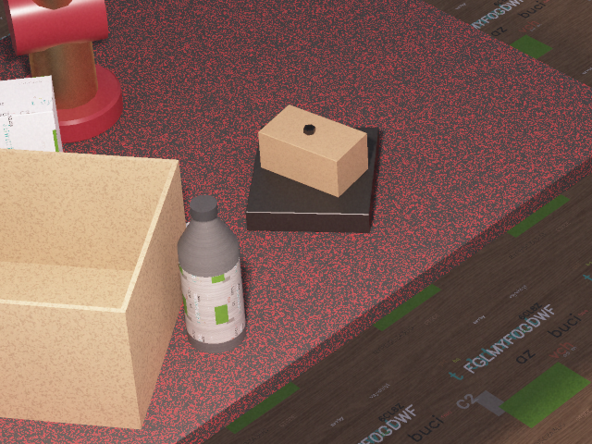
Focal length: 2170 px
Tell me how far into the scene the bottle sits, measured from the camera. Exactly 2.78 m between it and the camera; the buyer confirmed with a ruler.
The answer is 2.78 m.

